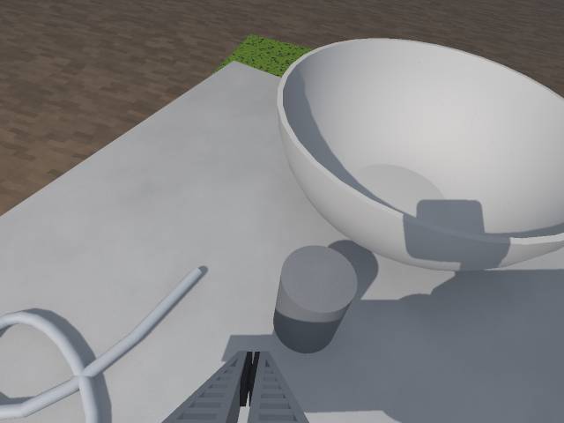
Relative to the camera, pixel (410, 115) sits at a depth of 27.6cm.
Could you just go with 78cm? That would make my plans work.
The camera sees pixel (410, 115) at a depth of 27.6cm.
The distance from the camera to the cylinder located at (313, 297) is 14.6cm.
